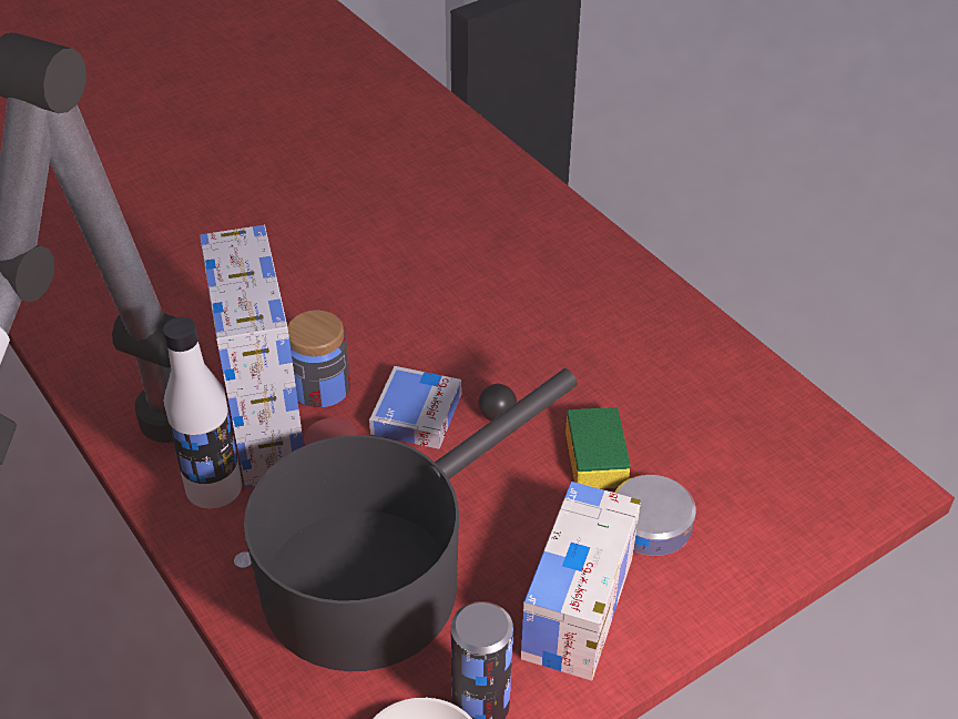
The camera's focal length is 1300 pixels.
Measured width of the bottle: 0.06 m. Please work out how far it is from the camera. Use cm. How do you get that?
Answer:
Actual size ≈ 6.0 cm (as stated)
Opposite edges: (168, 418), (227, 406)
Size in pixels = √((227 - 168)² + (418 - 406)²) = 60 px
Distance = focal length × actual size / size in pixels = 1300 × 6.0 / 60 = 130.0 cm
